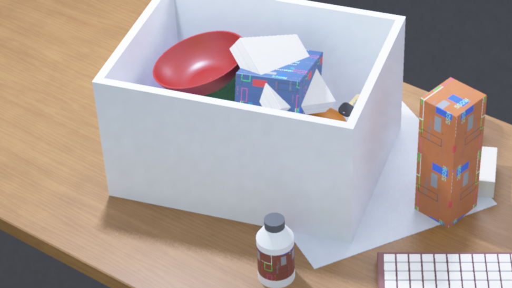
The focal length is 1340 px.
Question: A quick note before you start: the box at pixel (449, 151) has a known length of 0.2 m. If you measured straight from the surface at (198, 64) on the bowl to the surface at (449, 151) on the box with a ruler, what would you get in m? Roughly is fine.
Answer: 0.4 m

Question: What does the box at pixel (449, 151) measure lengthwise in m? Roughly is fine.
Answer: The stated value is 0.2 m.

